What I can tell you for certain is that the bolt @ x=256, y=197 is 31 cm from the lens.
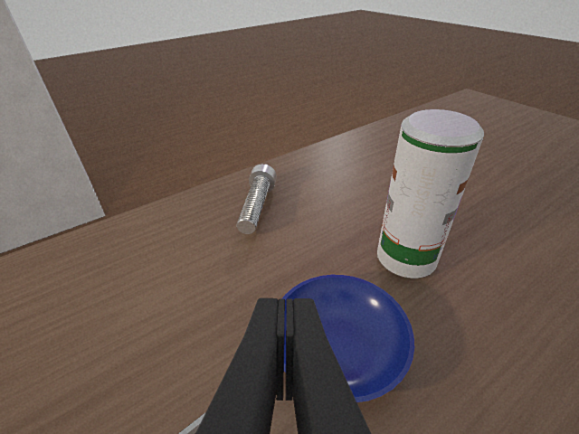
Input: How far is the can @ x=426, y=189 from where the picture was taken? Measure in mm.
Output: 204 millimeters
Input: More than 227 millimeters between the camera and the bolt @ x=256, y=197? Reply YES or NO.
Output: YES
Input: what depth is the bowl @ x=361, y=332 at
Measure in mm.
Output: 219 millimeters
